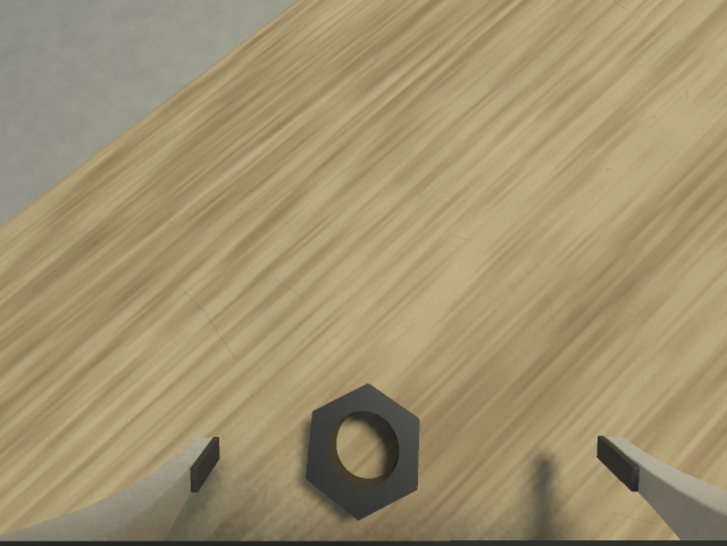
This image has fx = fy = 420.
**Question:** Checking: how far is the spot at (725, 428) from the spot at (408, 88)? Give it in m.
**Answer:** approx. 0.163 m

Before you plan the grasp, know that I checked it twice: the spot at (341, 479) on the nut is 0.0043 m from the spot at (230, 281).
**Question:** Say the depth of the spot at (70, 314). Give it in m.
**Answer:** approx. 0.161 m

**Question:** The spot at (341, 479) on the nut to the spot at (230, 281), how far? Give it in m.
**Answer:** About 0.081 m, going by the photo. Is 0.0043 m a typo?

